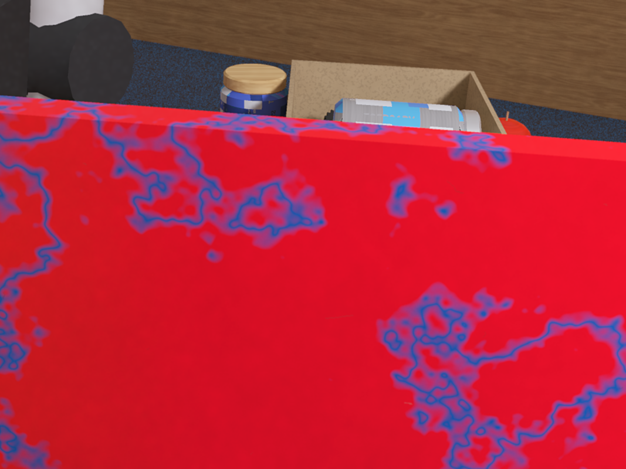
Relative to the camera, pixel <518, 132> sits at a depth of 103.1cm.
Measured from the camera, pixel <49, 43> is 92.4cm away.
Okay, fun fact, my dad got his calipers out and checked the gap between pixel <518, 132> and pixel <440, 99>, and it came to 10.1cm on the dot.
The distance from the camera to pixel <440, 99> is 109.2cm.
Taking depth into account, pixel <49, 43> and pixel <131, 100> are 265.3cm apart.
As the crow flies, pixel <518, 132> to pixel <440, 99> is 10.1cm.
